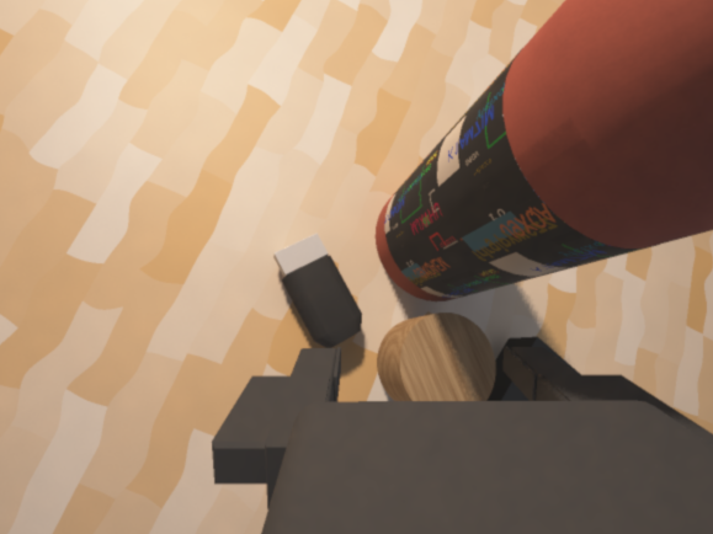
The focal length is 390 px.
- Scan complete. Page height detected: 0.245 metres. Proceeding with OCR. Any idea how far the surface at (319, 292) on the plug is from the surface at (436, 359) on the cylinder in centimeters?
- Around 5.5 centimetres, point to point.
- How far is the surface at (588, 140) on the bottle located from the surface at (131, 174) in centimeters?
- About 17.1 centimetres apart.
